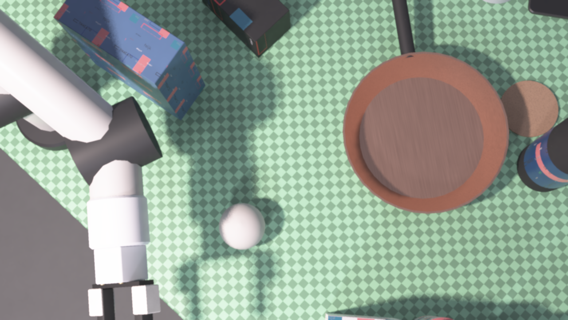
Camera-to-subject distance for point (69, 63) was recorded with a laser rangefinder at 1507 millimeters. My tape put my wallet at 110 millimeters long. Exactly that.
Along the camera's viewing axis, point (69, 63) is 1507 millimeters out.
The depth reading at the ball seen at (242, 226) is 1357 millimeters.
